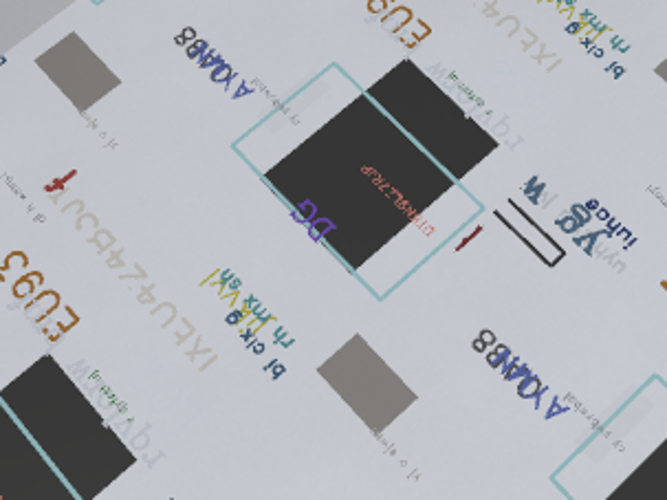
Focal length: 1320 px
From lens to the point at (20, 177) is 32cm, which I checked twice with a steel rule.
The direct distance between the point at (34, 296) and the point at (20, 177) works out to 3cm.
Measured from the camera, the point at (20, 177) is 32cm away.
